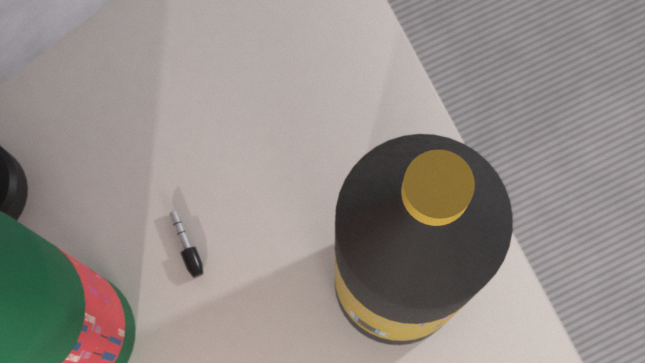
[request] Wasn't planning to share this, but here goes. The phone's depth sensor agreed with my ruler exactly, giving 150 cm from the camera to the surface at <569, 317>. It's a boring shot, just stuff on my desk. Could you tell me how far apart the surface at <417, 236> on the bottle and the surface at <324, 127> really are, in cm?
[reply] 30.4
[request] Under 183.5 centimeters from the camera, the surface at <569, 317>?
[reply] yes
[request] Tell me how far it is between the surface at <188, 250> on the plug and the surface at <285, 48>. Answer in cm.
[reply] 16.4
